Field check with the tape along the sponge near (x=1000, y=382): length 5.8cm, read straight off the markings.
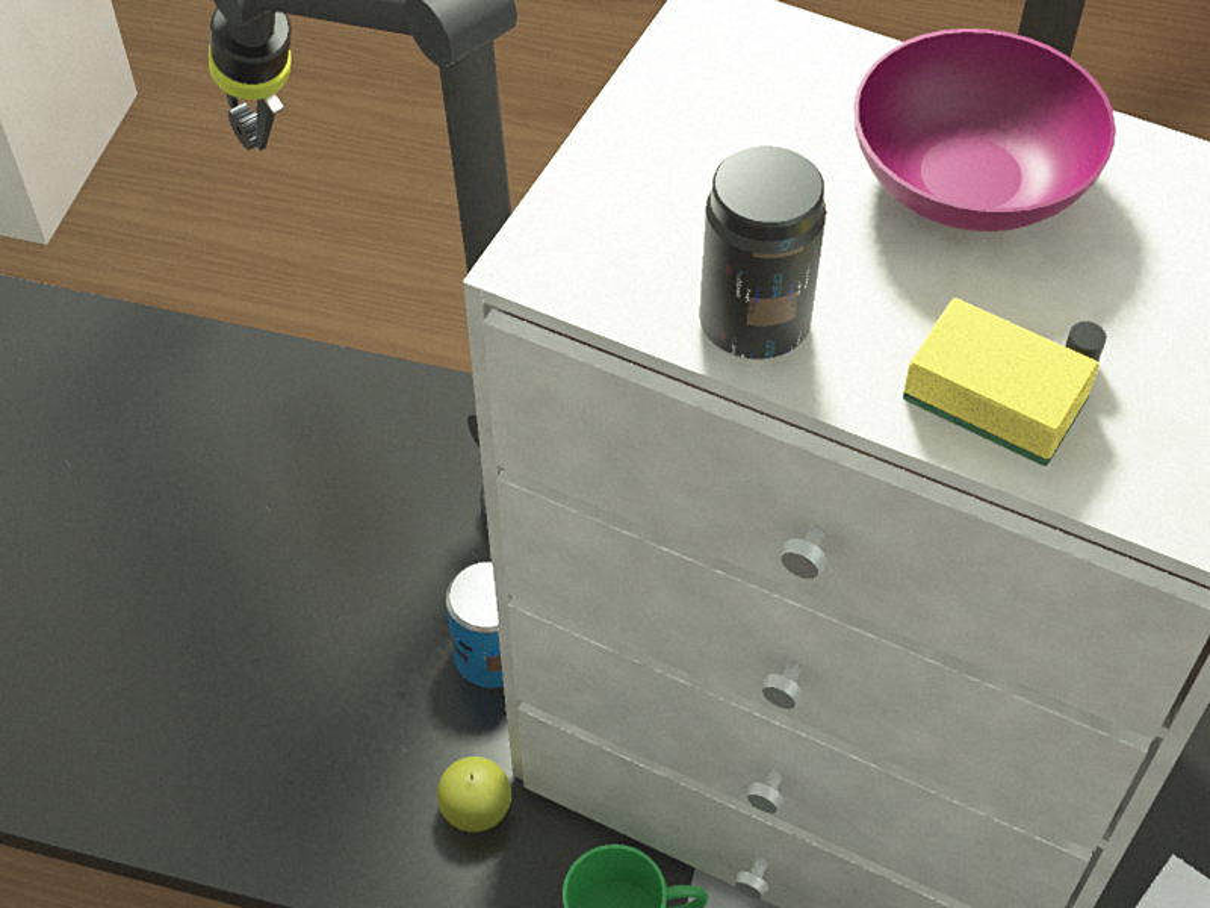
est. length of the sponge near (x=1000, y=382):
5.8cm
